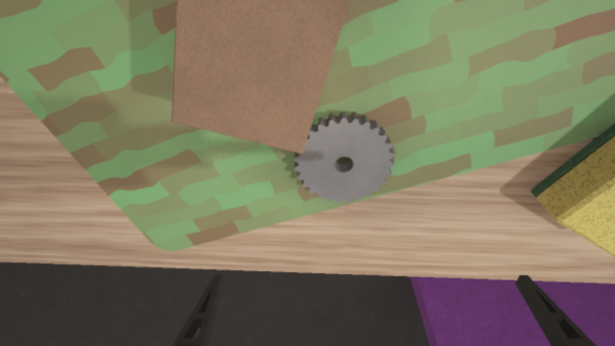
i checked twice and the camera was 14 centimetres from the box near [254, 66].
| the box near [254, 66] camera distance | 14 centimetres |
